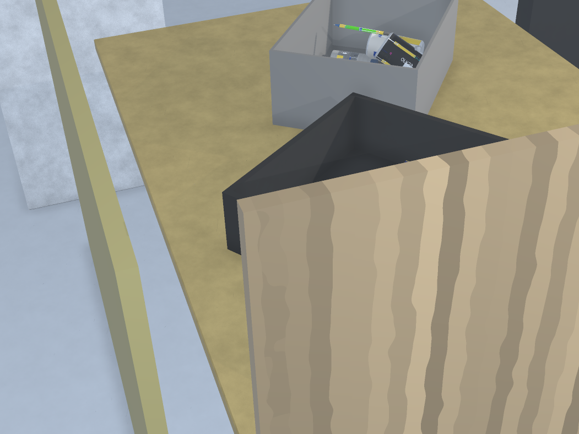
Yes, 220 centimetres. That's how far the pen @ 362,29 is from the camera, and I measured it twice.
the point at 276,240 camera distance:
85 centimetres
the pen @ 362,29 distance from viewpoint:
220 centimetres
